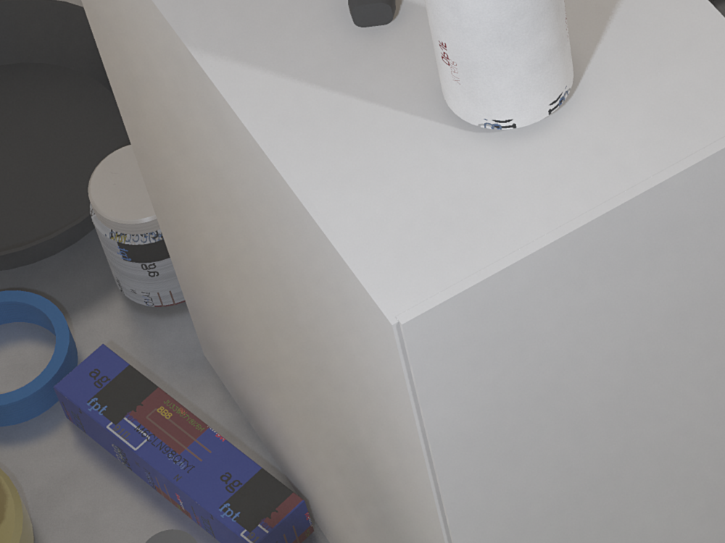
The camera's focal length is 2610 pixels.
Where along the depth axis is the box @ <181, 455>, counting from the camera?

Roughly 1.636m.

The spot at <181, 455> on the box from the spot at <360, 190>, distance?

Roughly 0.508m.

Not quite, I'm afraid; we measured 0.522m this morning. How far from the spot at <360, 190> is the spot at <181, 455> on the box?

0.522m.

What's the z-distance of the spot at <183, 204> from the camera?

Roughly 1.528m.

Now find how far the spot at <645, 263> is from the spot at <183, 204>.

Roughly 0.397m.

